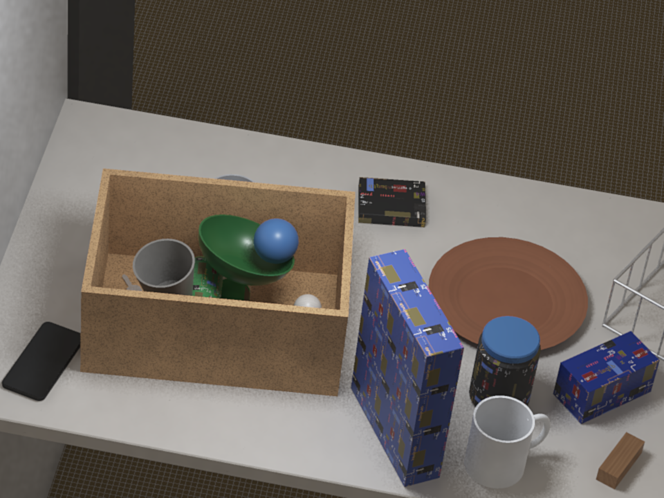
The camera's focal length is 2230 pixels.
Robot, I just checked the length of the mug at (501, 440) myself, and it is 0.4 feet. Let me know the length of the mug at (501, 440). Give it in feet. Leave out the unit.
0.4
